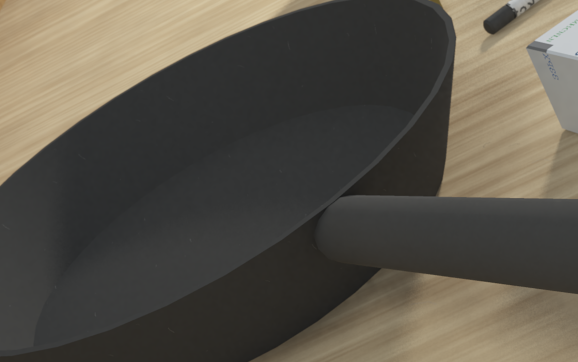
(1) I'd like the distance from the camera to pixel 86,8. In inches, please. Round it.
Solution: Somewhere near 40 inches.
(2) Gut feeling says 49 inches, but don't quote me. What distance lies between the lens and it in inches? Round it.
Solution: The depth is 40 inches.
